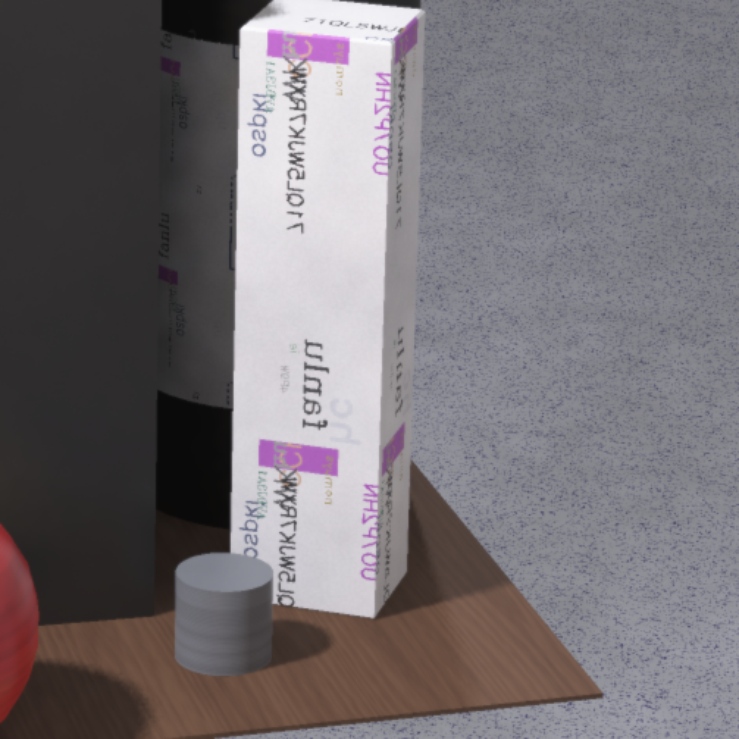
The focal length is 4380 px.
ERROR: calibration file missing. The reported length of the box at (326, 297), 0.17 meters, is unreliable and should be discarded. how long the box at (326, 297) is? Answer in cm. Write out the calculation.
Depth: about 127.3 cm
Endpoints: (313, 610), (333, 0)
Apparent size = sqrt((333 - 313)^2 + (610 - 0)^2) = 610 px
Actual size = depth * apparent size / focal length = 127.3 * 610 / 4380 = 17.7 cm
